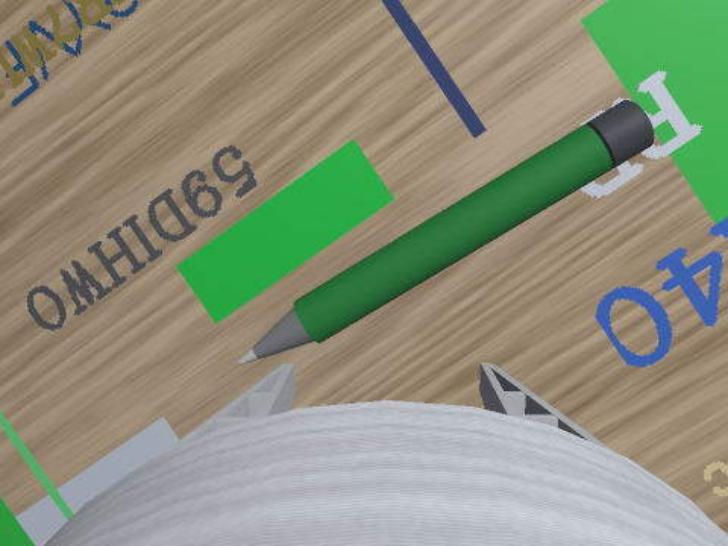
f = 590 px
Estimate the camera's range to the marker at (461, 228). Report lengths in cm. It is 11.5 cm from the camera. 11.5
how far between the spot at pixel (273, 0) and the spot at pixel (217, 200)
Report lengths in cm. 4.4
